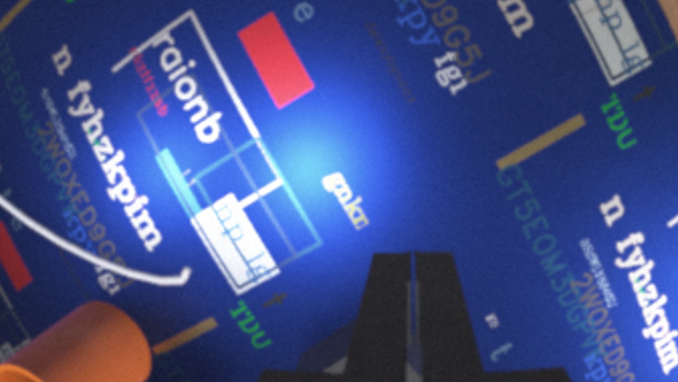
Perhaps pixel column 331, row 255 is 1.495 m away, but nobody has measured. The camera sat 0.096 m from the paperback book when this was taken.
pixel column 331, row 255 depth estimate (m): 0.263
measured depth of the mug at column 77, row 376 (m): 0.22
